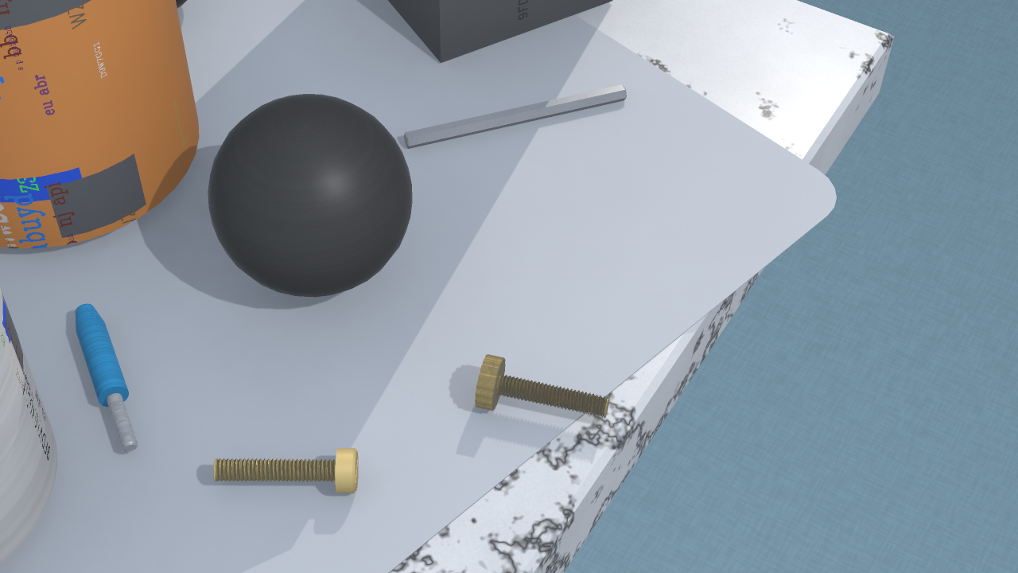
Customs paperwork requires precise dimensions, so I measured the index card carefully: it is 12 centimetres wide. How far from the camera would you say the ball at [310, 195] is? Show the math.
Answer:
True size ≈ 5.4 cm
Edge pixels: (207, 195), (411, 195)
Size in pixels = 411 − 207 = 204 px
Focal length ≈ 1460 px
Distance from the camera = focal length × true size / size in pixels = 1460 × 5.4 / 204 = 38.6 cm
